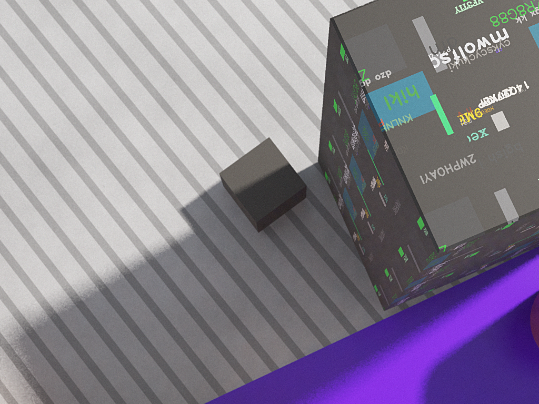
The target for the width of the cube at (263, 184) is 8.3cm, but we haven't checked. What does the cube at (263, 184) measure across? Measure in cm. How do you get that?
Depth ≈ 42.4 cm
Opposite edges: (237, 204), (290, 164)
Span in pixels = √((290 - 237)² + (204 - 164)²) = 66 px
Focal length ≈ 1010 px
Real span = depth · span in pixels / focal length = 42.4 · 66 / 1010 = 2.8 cm
